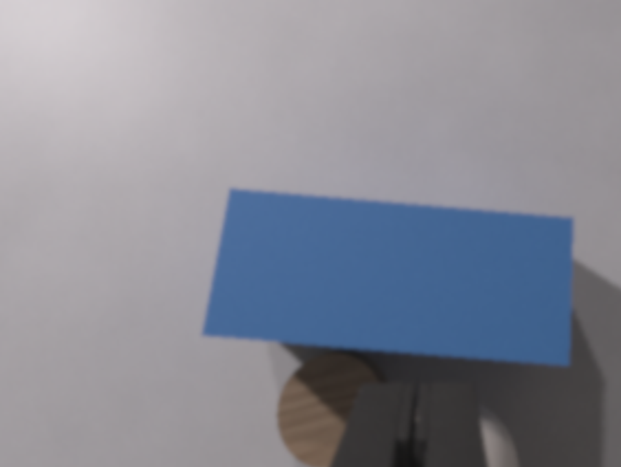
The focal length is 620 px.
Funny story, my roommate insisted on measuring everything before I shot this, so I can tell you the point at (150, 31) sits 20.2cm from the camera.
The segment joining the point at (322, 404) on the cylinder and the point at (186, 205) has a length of 6.9cm.
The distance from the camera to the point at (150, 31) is 20.2cm.
